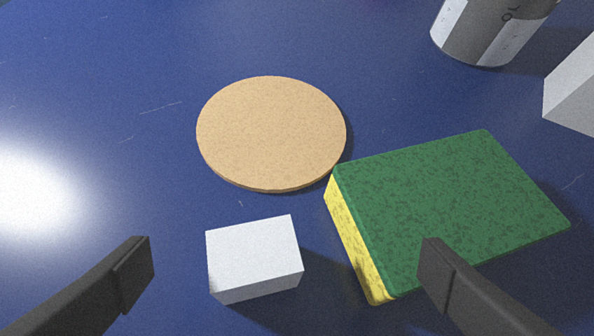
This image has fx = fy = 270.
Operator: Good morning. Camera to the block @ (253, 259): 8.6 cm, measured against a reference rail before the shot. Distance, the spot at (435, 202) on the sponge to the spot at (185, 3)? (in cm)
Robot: 23.4 cm
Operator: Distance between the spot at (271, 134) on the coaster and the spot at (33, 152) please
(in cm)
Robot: 11.7 cm
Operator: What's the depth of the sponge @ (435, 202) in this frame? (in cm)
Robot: 10.4 cm
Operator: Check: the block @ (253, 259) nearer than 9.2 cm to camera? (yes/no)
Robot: yes
